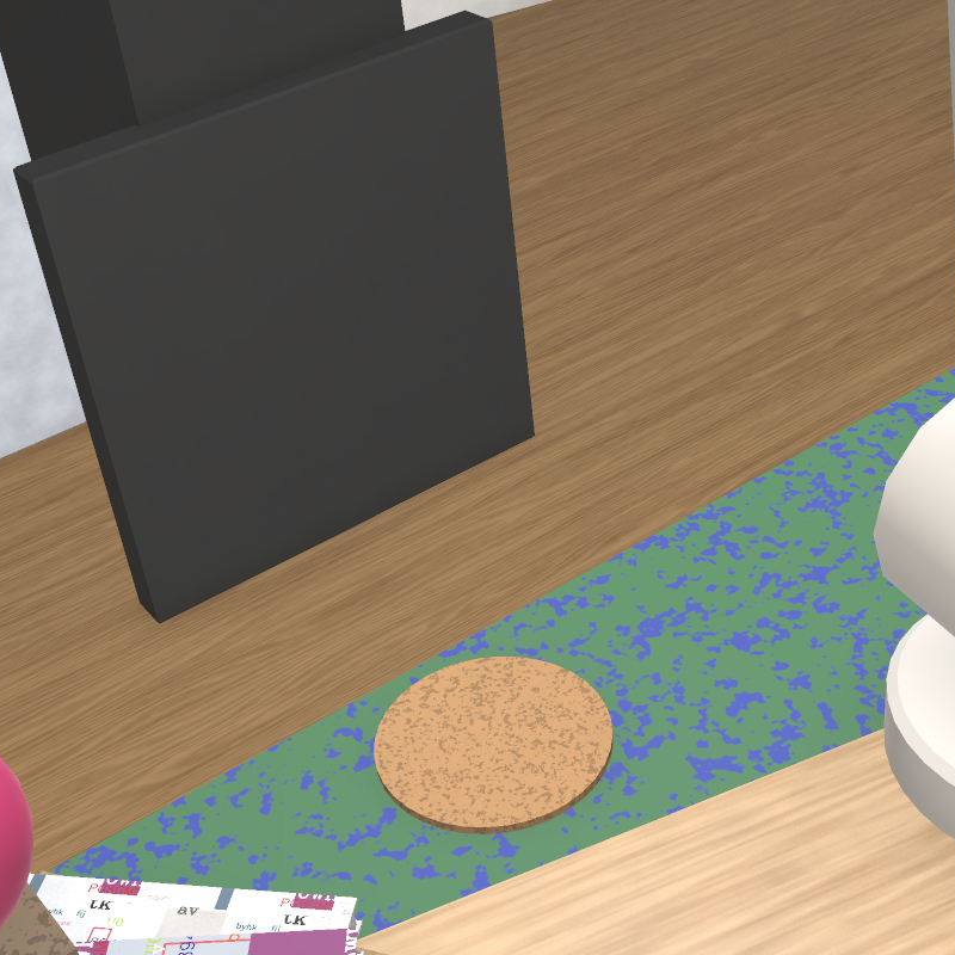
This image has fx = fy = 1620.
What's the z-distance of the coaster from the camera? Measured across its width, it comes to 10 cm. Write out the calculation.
Physical span = 10.0 cm (as stated)
Edges: (376, 768), (610, 721)
Apparent span = sqrt((610 - 376)^2 + (768 - 721)^2) = 239 px
Distance from the camera = focal length * physical span / apparent span = 1620 * 10.0 / 239 = 67.8 cm
